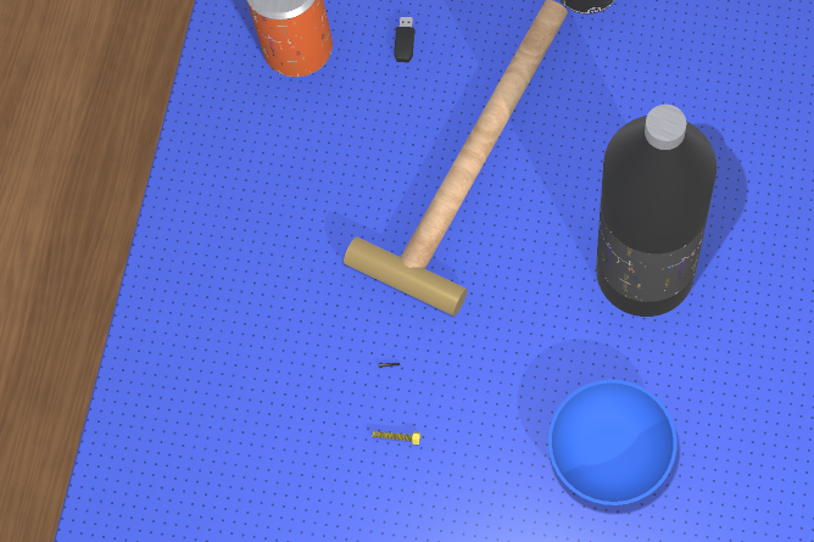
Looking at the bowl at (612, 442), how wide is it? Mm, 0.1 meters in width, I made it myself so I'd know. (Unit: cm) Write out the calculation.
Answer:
Physical span ≈ 10.0 cm (given)
There's nothing to calculate: the width is 10.0 cm.
